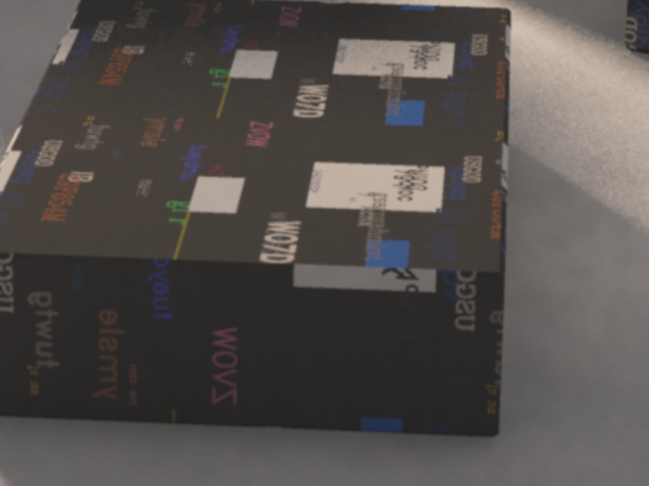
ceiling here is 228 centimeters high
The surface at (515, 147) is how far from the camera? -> 52.9 centimeters
